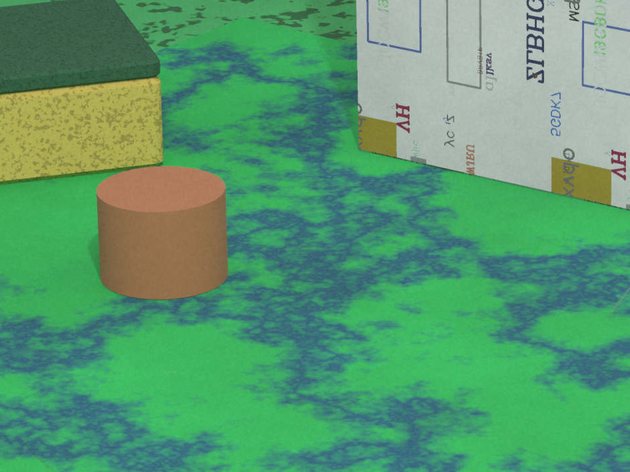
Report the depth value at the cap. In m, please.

1.118 metres

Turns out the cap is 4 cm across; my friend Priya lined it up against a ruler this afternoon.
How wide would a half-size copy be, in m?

0.02 metres

